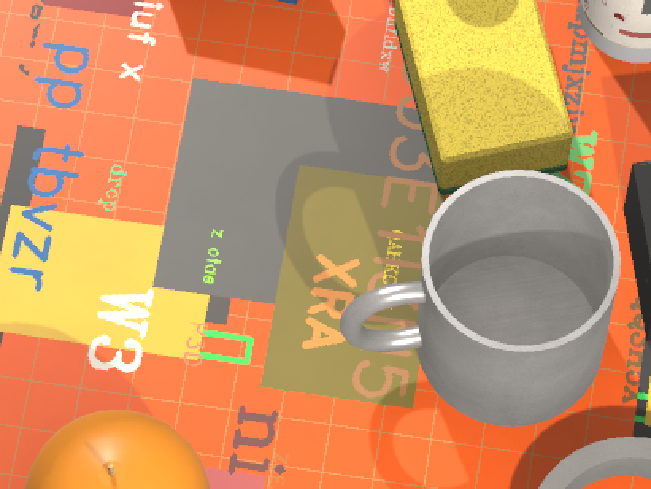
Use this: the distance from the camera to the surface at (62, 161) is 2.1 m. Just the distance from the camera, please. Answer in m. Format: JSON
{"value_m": 2.1}
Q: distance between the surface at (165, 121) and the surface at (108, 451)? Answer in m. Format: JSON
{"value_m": 0.3}
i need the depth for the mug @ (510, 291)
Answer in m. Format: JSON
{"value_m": 2.1}
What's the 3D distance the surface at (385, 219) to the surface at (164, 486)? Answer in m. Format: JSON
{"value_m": 0.3}
